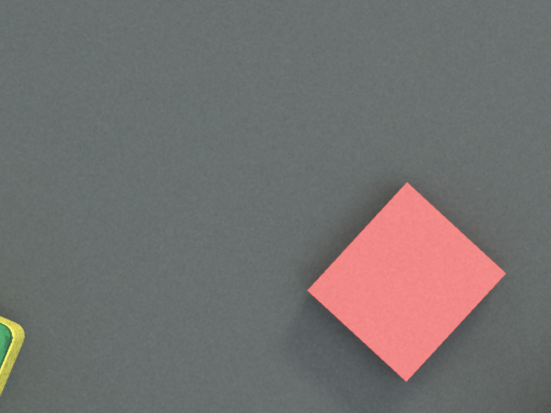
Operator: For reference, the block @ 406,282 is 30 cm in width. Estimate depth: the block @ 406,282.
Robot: About 571 mm
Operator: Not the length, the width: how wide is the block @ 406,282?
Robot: Roughly 30 mm. The 30 cm figure must have the wrong number or unit.
